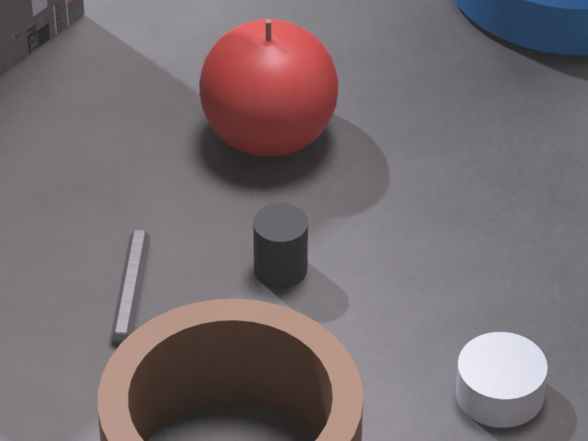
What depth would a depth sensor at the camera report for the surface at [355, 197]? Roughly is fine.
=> 106 cm
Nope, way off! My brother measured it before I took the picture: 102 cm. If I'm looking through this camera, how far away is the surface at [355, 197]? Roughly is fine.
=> 102 cm
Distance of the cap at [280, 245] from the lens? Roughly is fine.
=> 97 cm
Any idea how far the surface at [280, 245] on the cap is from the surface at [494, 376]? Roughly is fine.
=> 10 cm
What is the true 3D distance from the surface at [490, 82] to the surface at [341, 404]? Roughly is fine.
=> 24 cm
